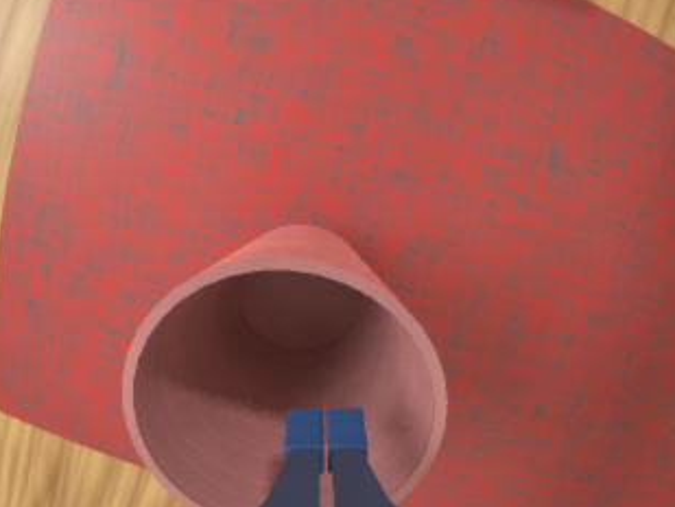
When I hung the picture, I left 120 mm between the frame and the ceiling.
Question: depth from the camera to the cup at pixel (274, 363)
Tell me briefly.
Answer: The depth is 218 mm.

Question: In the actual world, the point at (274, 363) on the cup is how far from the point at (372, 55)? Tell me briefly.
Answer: approx 132 mm

